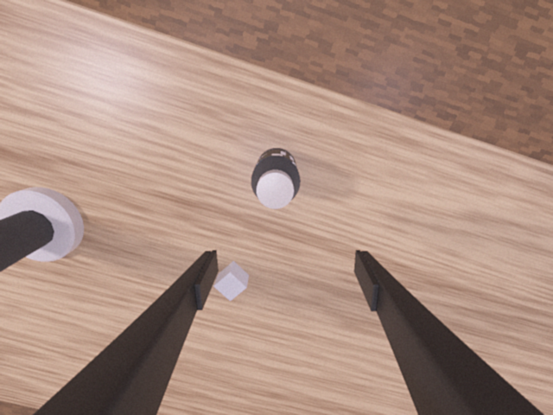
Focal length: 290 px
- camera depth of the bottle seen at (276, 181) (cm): 23.3
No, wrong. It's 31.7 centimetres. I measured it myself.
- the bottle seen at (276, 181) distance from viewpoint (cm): 31.7
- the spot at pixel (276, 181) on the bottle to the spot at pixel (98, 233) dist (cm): 35.7
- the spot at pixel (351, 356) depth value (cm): 57.1
